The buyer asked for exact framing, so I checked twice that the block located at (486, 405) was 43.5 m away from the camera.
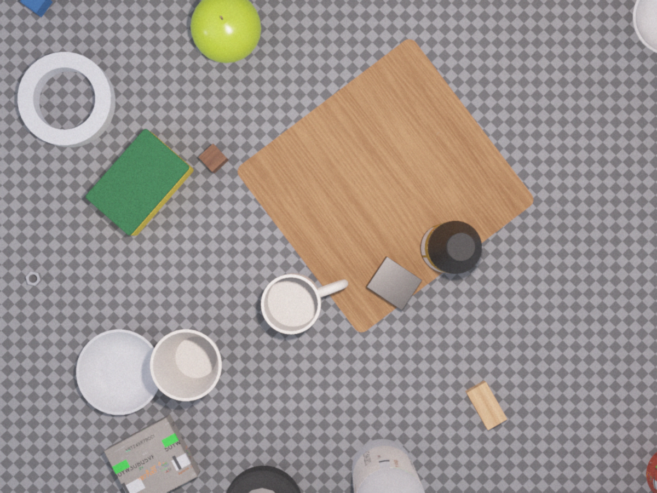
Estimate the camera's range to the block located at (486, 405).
That 43.5 m doesn't fit this picture. I'd estimate 43.5 inches.
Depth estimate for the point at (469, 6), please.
about 44.2 inches
